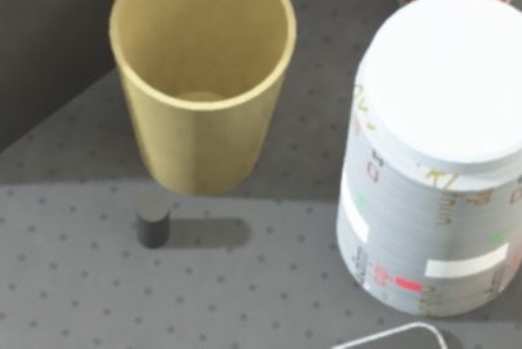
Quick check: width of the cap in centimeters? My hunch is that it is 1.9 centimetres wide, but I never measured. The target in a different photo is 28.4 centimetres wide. About 1.4 centimetres.
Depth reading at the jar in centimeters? About 102.4 centimetres.
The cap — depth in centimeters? About 114.3 centimetres.
